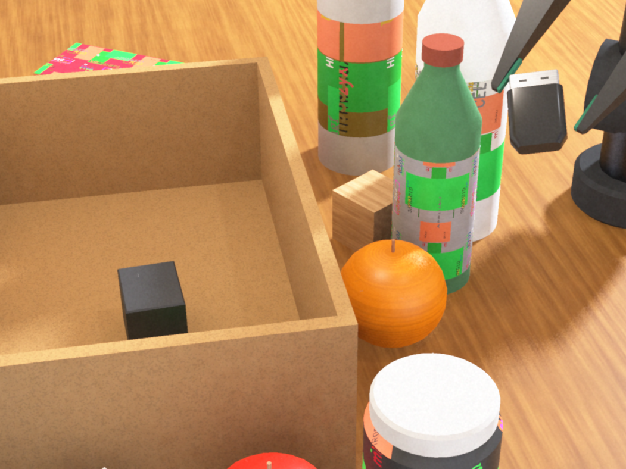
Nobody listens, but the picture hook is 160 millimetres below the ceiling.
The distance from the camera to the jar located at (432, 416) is 580 millimetres.
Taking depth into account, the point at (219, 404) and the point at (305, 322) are 74 millimetres apart.
